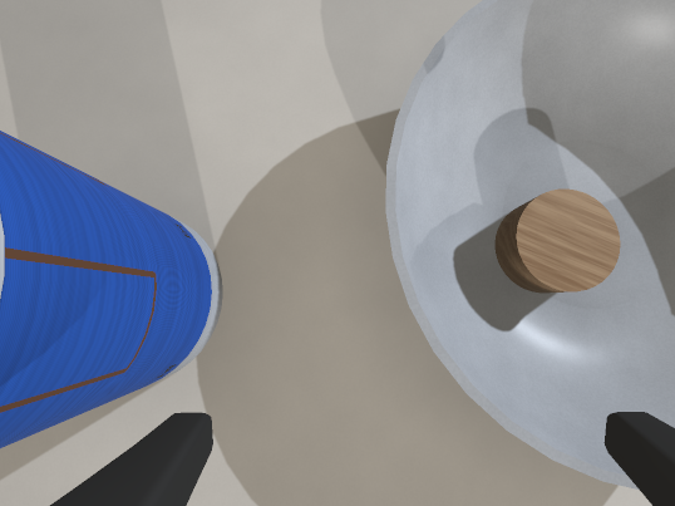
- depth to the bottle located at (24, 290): 0.07 m
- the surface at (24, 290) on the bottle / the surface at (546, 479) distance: 0.18 m
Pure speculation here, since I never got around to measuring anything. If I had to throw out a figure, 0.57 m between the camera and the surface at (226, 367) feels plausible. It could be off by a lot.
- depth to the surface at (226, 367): 0.17 m
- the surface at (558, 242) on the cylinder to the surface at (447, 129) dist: 0.06 m
